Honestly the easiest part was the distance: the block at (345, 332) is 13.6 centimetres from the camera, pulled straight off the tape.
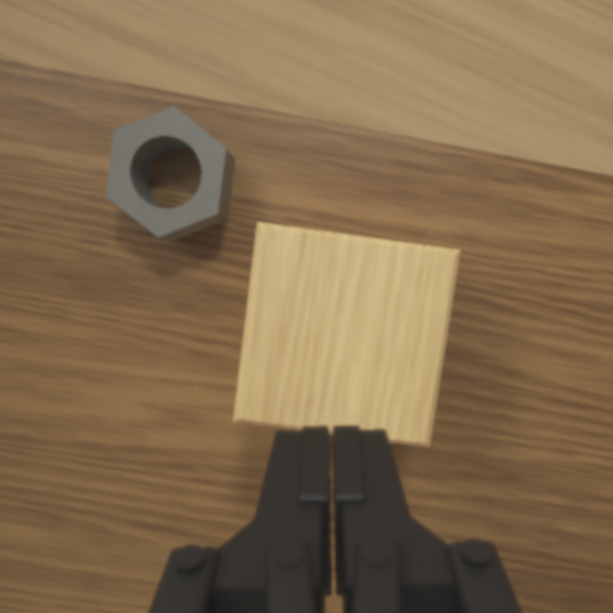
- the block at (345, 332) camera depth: 13.6 centimetres.
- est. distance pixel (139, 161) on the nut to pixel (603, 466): 17.1 centimetres.
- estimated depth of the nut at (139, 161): 17.2 centimetres.
